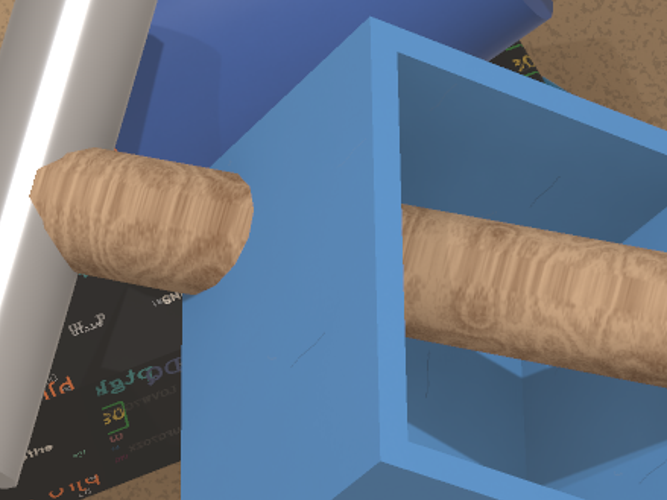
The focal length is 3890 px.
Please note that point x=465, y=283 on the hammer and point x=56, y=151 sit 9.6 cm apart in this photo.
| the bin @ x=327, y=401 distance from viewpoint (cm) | 75.9 |
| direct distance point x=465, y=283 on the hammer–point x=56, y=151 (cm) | 9.6 |
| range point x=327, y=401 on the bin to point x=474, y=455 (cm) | 9.7 |
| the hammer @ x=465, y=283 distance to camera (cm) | 79.6 |
